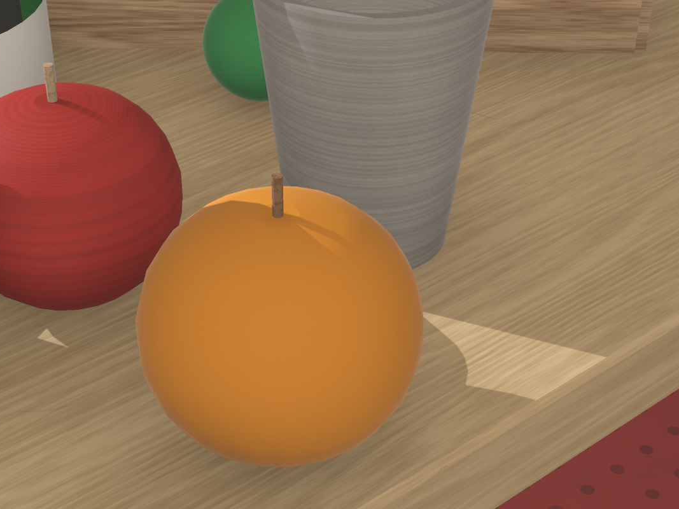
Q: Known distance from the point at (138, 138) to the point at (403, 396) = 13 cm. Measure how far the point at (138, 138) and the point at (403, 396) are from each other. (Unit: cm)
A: 13 cm
